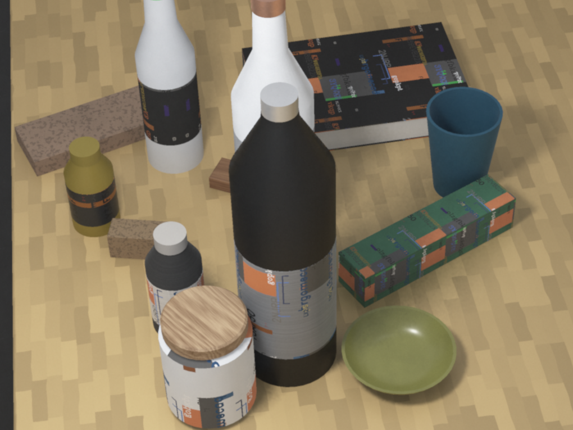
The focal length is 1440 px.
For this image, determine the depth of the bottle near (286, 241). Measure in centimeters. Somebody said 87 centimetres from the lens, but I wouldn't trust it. 117.6 centimetres.
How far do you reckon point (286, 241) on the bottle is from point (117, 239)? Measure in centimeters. 28.9 centimetres.
